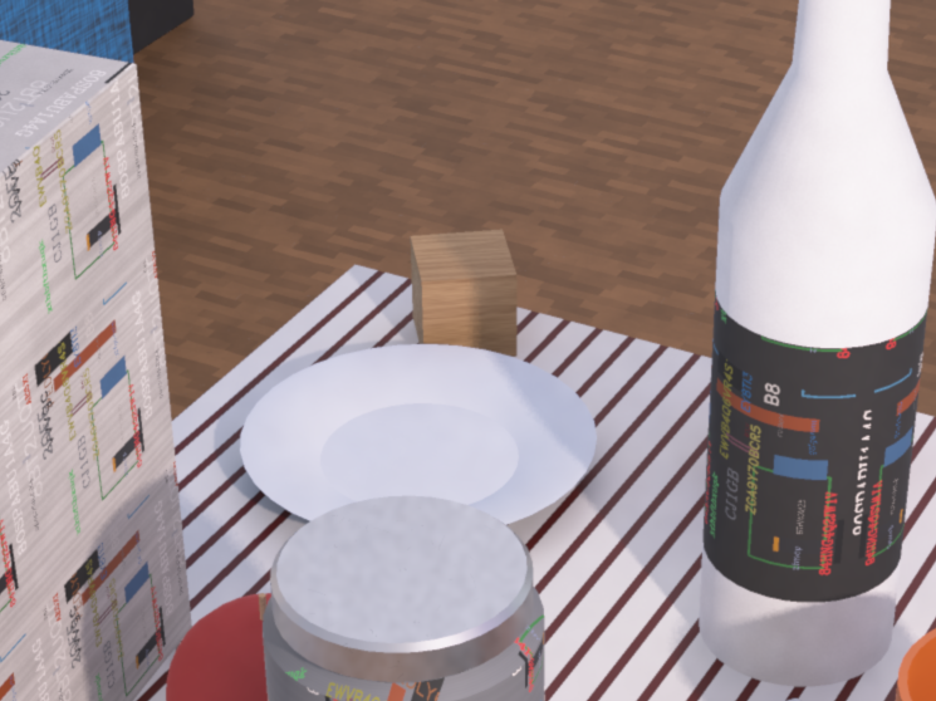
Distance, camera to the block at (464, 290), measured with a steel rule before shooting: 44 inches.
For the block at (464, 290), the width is 2 inches.
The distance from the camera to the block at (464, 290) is 44 inches.
